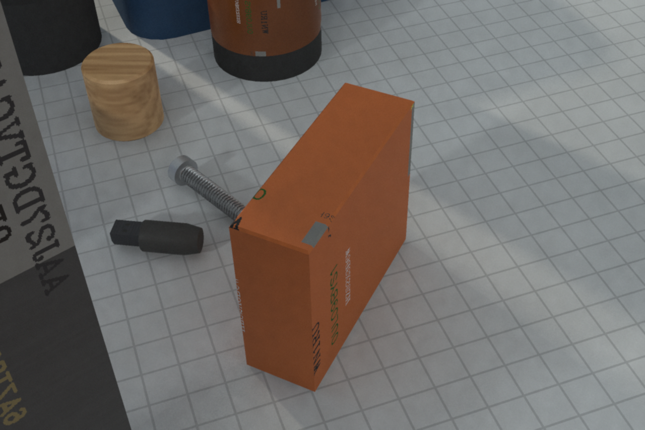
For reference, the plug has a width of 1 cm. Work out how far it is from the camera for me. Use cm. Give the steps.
Physical span = 1.0 cm (your figure)
Edges: (155, 252), (158, 220)
Apparent span = √((158 − 155)² + (252 − 220)²) = 32 px
Focal length ≈ 880 px
Distance = focal length × physical span / apparent span = 880 × 1.0 / 32 = 27.5 cm
